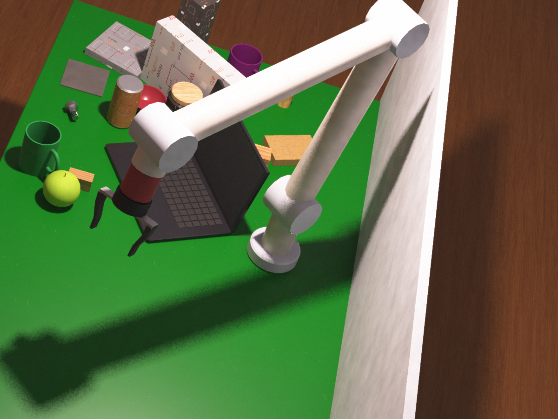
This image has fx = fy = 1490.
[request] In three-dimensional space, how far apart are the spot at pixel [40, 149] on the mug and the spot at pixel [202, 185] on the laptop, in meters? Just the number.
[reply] 0.41
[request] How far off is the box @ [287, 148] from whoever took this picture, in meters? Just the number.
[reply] 3.71
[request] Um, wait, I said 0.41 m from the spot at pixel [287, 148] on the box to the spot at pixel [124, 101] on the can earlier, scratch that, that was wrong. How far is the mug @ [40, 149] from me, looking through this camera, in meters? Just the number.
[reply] 3.36
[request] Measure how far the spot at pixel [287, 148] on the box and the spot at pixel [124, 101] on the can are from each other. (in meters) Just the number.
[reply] 0.43
